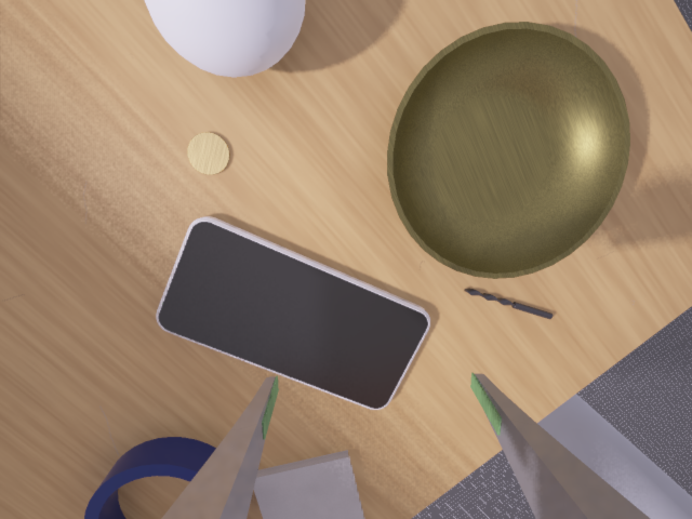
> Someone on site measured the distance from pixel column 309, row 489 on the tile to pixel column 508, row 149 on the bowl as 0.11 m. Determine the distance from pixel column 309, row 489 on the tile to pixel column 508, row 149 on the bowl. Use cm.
11 cm
